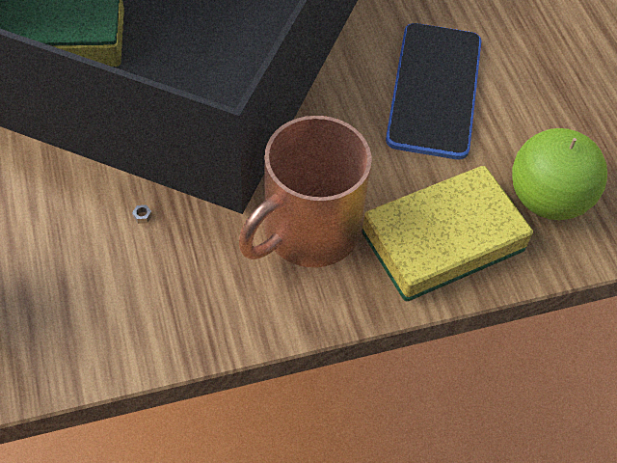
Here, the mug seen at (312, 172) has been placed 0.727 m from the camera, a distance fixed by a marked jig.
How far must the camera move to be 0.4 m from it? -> 0.327 m.
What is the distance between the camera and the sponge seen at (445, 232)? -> 0.697 m.
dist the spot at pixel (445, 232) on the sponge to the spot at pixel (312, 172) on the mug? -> 0.115 m.
